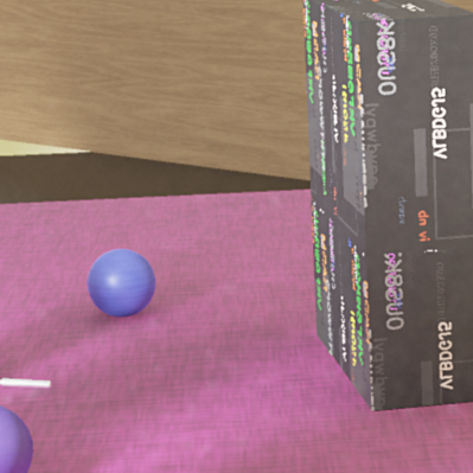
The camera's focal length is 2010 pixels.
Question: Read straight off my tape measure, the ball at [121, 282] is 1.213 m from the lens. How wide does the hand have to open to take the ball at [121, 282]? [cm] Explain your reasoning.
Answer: Distance from the camera = 121.3 cm, as given
Edges: (88, 283), (154, 283)
Span in pixels = 154 − 88 = 66 px
True span = distance from the camera × span in pixels ÷ focal length = 121.3 × 66 ÷ 2010 = 4.0 cm
